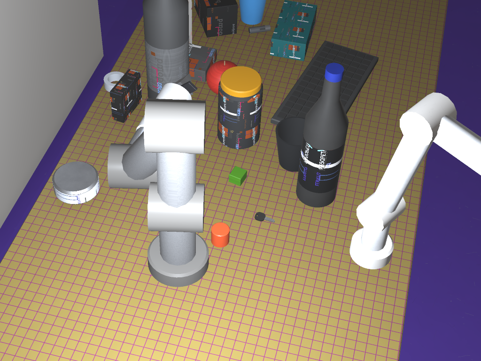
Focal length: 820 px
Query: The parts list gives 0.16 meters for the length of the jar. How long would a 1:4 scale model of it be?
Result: 0.04 meters
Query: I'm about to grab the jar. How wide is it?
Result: 0.08 meters
